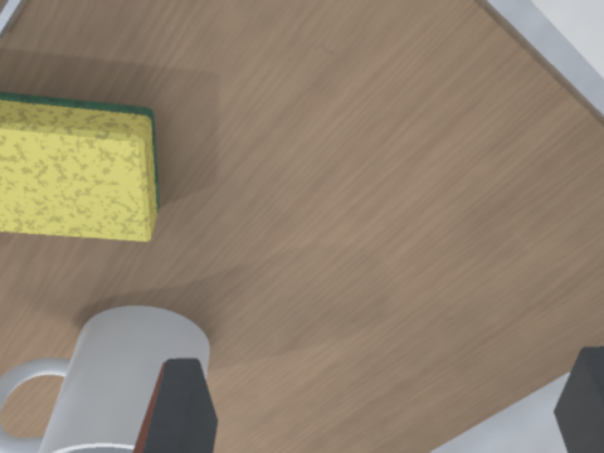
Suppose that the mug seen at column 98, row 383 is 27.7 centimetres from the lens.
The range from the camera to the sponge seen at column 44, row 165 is 22.2 centimetres.
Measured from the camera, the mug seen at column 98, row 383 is 27.7 centimetres away.
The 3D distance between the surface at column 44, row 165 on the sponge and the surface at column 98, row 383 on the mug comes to 11.4 centimetres.
